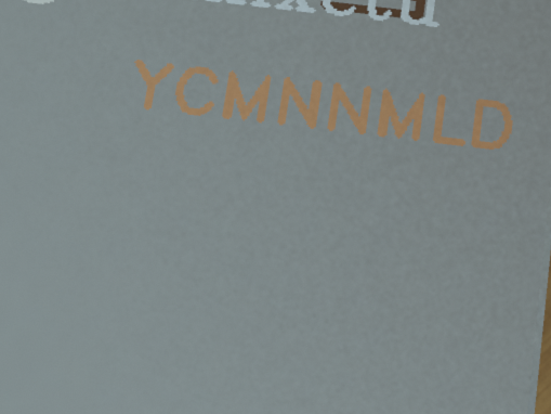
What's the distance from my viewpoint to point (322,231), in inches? About 11 inches.
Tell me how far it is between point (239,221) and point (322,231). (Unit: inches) About 0.4 inches.
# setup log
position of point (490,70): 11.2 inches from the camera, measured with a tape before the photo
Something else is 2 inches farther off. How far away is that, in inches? 13.2 inches.
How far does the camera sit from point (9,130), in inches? About 11.1 inches.
